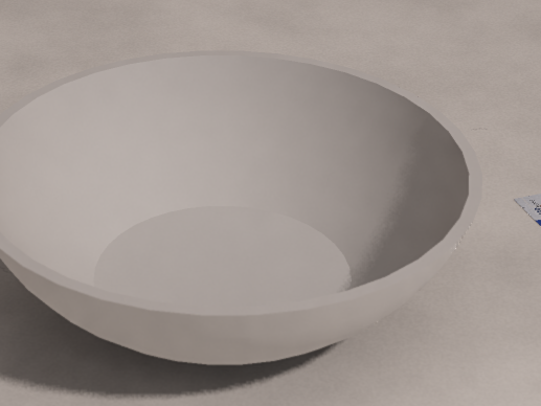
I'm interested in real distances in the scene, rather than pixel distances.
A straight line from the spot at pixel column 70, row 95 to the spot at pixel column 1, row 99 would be 7 cm long.
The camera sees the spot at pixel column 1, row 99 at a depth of 42 cm.
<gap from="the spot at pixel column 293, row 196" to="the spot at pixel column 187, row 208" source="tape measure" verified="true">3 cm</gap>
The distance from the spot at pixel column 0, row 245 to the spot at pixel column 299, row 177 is 11 cm.
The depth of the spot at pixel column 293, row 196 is 39 cm.
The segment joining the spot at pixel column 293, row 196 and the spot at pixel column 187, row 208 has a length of 3 cm.
